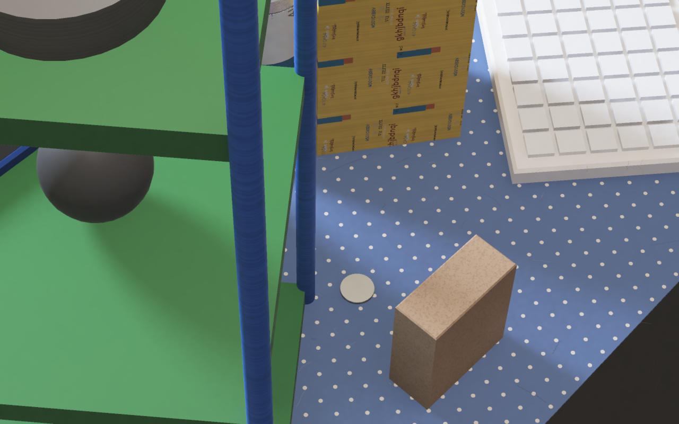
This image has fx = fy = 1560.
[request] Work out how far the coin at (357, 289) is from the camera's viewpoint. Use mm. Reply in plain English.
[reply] The z-distance from the camera to the coin at (357, 289) is 884 millimeters.
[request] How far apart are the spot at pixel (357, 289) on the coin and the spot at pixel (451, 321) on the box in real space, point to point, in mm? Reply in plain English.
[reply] A straight line from the spot at pixel (357, 289) on the coin to the spot at pixel (451, 321) on the box would be 107 millimeters long.
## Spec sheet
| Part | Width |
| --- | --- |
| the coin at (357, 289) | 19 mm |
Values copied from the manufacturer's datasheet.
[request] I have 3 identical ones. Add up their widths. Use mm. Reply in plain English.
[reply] Going by the figure you gave, it's 57 millimeters.
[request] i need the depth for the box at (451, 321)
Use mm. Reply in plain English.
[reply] The camera sees the box at (451, 321) at a depth of 779 millimeters.
